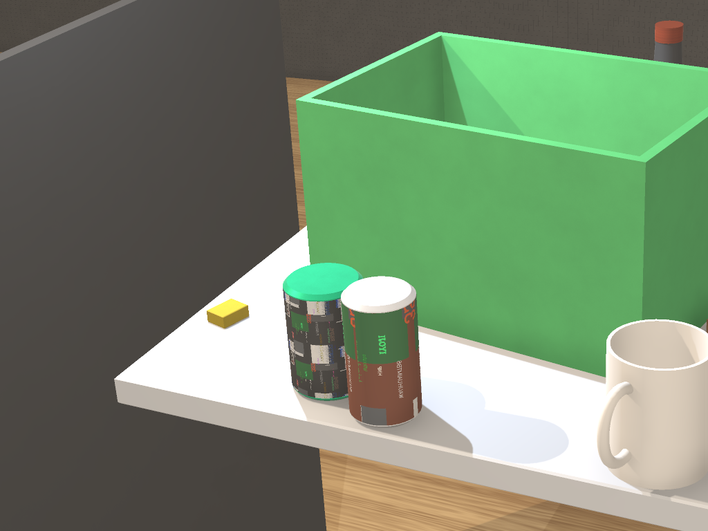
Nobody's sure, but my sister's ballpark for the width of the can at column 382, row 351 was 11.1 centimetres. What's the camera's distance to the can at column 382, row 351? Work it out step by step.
Actual span ~ 6.5 cm
Endpoints: (345, 354), (419, 350)
Span in pixels = sqrt((419 - 345)**2 + (354 - 350)**2) = 74 px
Focal length ~ 1410 px
Depth = focal length * actual span / span in pixels = 1410 * 6.5 / 74 = 123.9 cm
